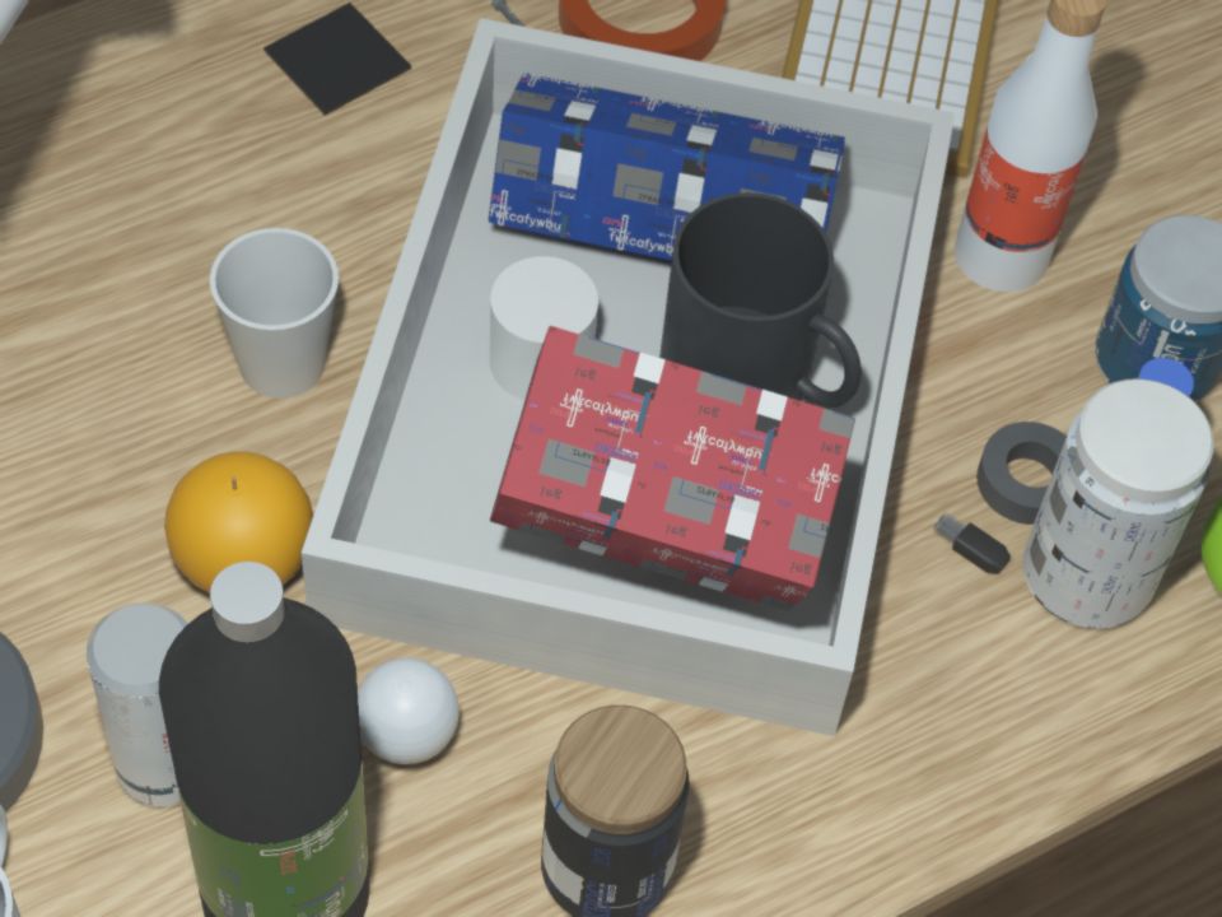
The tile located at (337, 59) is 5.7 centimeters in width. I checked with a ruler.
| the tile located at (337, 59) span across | 5.7 centimeters |
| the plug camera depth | 118 centimeters |
